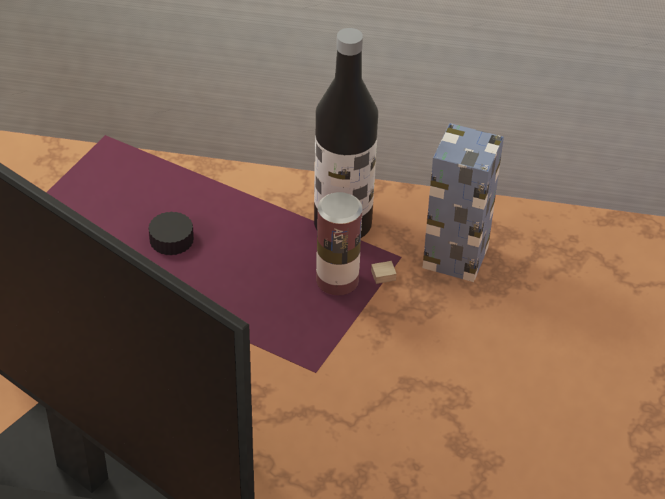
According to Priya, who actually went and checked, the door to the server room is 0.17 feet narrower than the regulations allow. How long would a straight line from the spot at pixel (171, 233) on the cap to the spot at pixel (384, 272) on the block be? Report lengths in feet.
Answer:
roughly 0.9 feet
